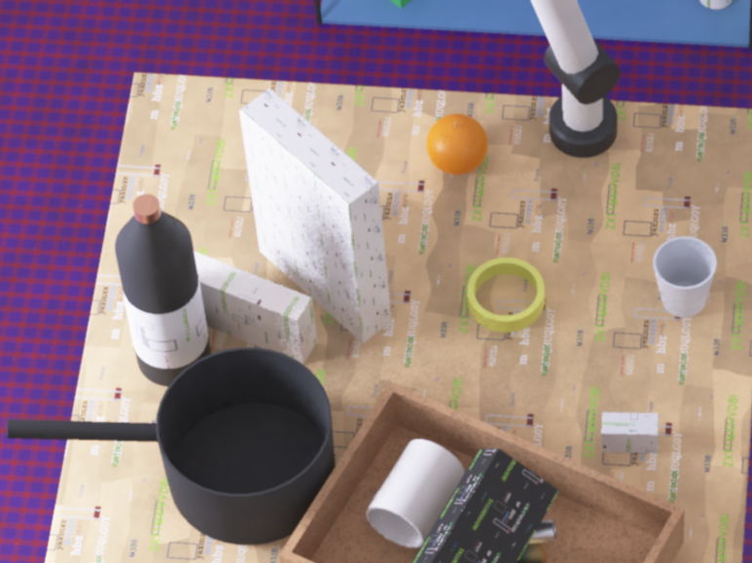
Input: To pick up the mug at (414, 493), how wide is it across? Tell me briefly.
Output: I'd put it at 7 cm.
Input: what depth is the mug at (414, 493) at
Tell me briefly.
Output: Around 431 cm.
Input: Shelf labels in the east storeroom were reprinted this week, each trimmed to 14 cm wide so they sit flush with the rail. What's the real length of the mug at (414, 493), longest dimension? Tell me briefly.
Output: Looks like 12 cm.
